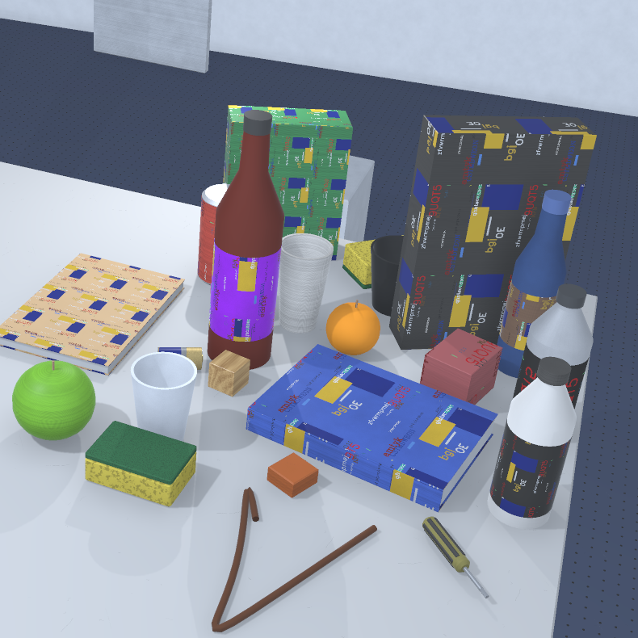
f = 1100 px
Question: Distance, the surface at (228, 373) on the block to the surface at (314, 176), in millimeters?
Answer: 356 mm

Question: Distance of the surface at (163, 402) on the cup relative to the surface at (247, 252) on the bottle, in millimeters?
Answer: 200 mm

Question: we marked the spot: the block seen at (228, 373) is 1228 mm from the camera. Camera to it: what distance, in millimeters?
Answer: 1228 mm

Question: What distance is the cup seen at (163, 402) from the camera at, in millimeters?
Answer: 1107 mm

